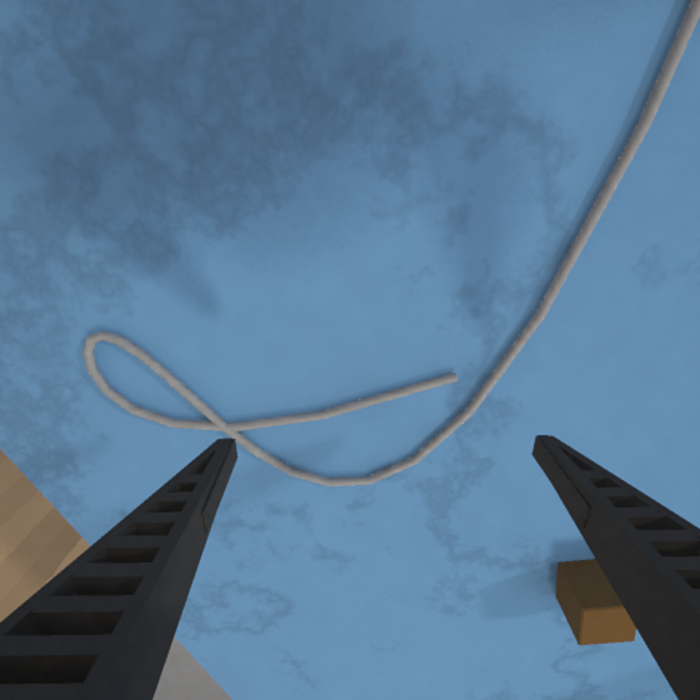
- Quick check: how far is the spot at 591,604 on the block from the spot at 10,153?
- The distance is about 255 mm.
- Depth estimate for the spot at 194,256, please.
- Looks like 129 mm.
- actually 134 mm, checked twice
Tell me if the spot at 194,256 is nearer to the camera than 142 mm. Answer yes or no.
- Yes.
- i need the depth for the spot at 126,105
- The camera is 117 mm from the spot at 126,105.
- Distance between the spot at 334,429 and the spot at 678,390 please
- I get 130 mm.
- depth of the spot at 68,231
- That's 132 mm.
